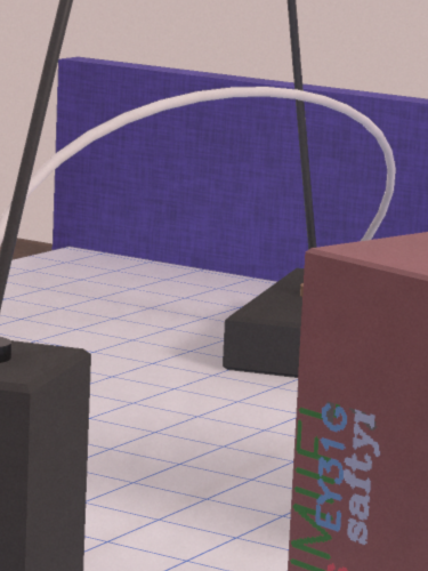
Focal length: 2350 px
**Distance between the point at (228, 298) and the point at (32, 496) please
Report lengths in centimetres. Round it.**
roughly 56 centimetres

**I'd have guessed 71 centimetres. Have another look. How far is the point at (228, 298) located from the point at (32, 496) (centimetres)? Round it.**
roughly 56 centimetres

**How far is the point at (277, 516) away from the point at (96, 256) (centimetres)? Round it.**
roughly 49 centimetres

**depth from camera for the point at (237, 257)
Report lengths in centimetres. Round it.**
roughly 130 centimetres

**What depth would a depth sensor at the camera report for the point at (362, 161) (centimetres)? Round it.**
roughly 125 centimetres

